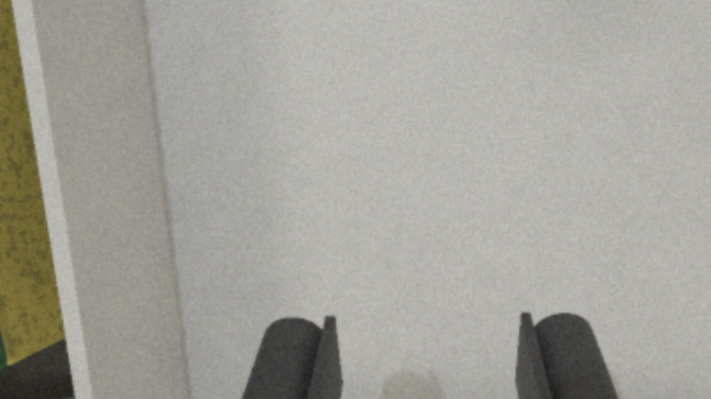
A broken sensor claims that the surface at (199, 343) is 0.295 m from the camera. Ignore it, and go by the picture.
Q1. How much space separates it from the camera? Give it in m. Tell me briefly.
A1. Close to 0.174 m.

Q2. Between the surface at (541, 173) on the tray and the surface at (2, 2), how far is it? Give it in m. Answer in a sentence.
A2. I'd say 0.137 m.

